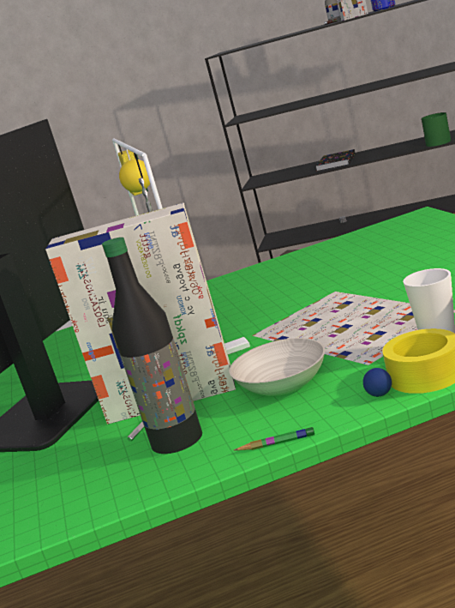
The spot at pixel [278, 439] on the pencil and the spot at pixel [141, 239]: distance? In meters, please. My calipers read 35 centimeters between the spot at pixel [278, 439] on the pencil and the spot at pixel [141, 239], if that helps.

0.35

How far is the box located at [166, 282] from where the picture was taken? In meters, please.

1.192

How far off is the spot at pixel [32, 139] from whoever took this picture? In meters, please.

1.398

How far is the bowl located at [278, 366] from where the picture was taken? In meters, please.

1.264

